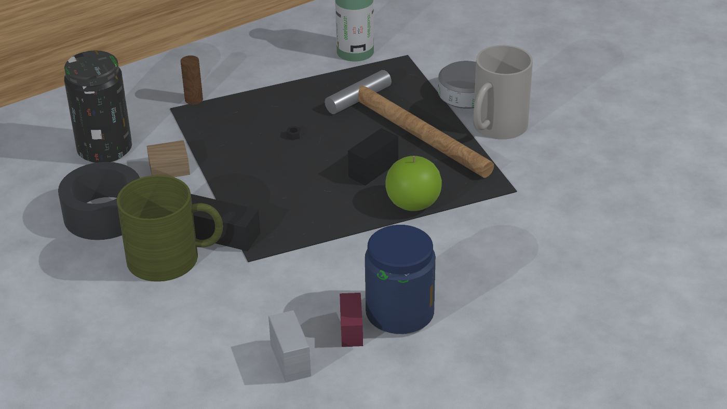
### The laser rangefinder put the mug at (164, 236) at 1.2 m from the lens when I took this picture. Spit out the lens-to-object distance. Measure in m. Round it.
1.2 m

